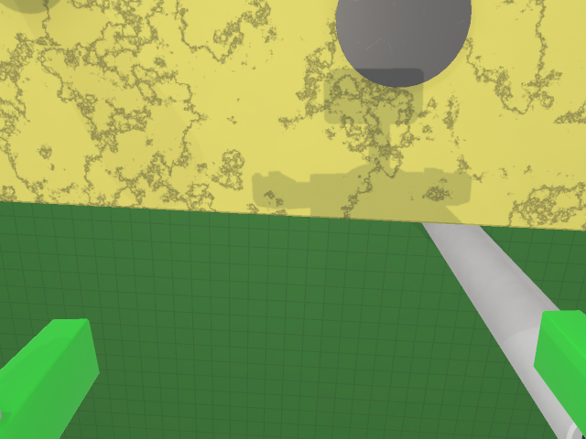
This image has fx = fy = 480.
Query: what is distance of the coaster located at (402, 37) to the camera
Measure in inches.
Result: 14.4 in from the camera.
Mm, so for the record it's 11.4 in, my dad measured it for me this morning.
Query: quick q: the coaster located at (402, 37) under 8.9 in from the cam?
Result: no
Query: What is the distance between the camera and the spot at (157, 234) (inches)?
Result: The depth is 44.6 in.
